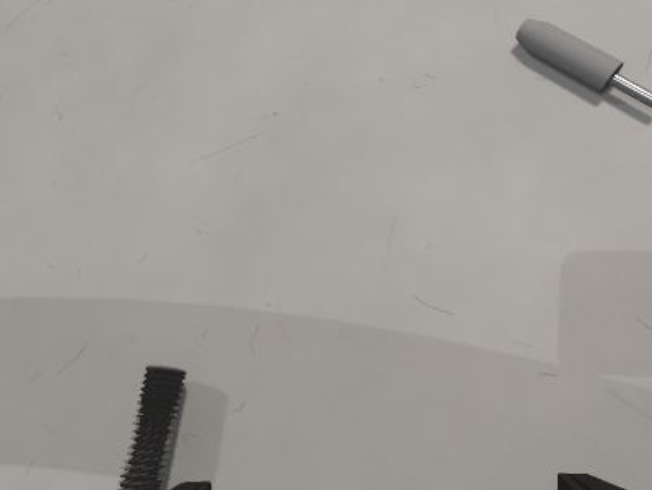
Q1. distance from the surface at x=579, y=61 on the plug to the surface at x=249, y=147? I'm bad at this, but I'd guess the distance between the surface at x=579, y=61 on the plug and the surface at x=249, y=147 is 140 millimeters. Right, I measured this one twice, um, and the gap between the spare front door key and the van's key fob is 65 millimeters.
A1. 120 millimeters

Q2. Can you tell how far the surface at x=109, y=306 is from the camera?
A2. 156 millimeters

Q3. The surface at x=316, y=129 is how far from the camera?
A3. 179 millimeters

